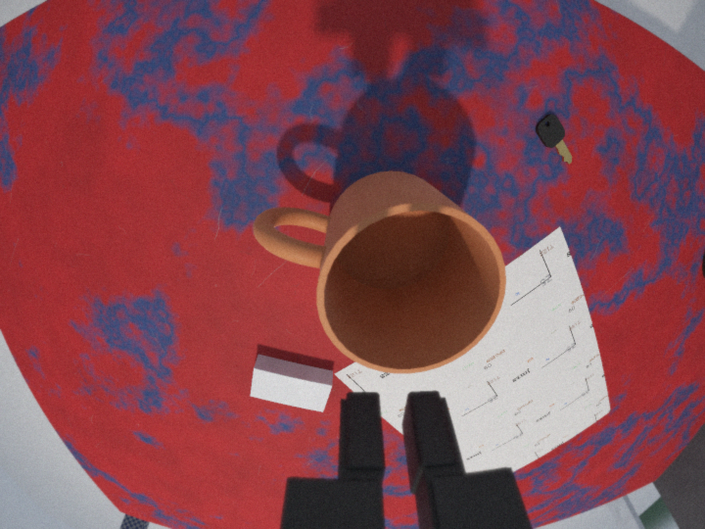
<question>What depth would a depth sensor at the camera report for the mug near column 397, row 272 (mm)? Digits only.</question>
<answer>223</answer>
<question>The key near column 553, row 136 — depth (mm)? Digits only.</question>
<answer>185</answer>
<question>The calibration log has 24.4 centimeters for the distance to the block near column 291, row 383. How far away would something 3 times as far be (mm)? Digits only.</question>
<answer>732</answer>
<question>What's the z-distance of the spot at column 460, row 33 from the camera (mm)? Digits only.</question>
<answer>164</answer>
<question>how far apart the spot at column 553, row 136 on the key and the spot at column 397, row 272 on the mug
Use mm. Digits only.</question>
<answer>144</answer>
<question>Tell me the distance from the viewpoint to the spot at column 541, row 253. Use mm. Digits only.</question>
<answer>223</answer>
